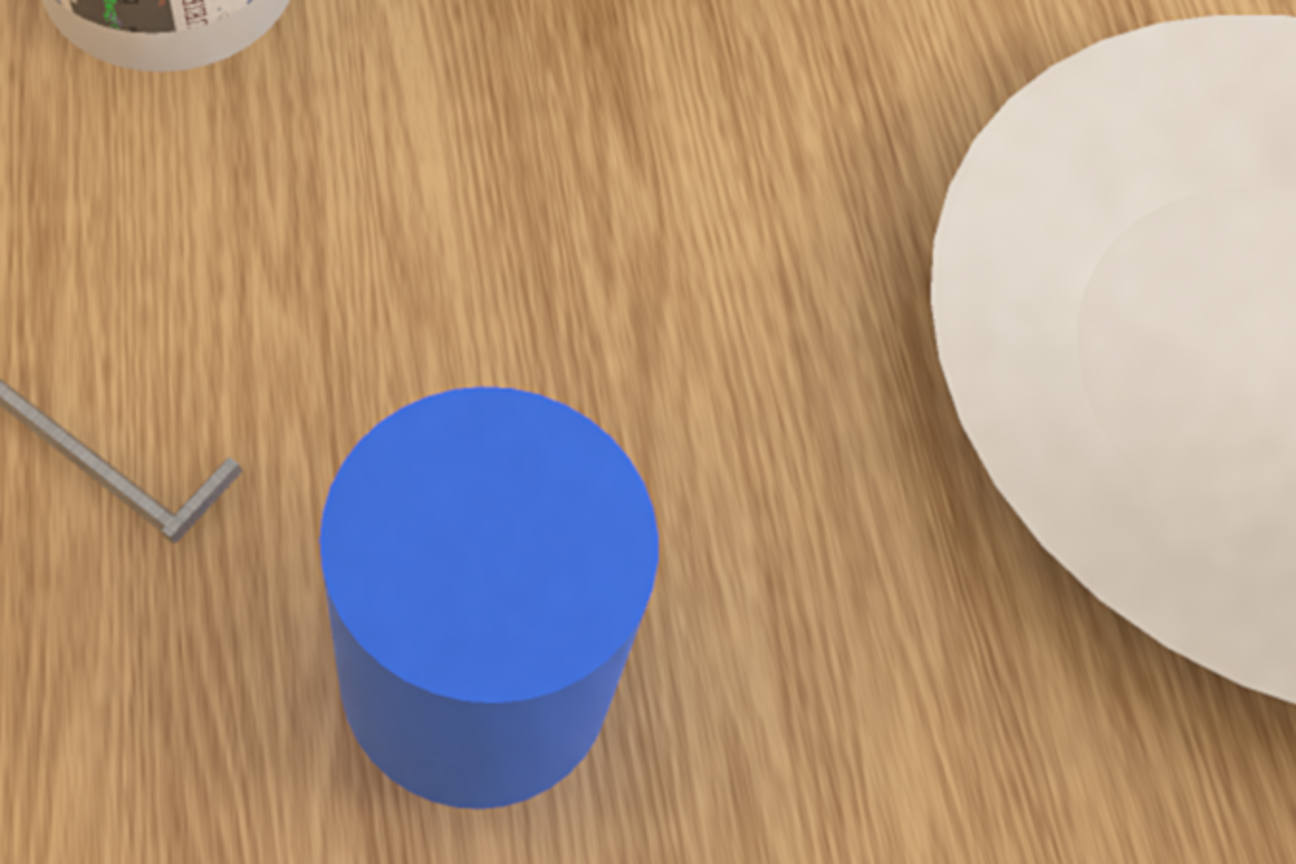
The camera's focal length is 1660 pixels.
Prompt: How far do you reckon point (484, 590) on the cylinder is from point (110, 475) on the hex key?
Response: Roughly 0.118 m

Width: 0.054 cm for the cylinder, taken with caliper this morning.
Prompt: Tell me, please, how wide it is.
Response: About 0.054 m, going by the photo. Is 0.054 cm a typo?

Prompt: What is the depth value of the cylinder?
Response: Roughly 0.274 m

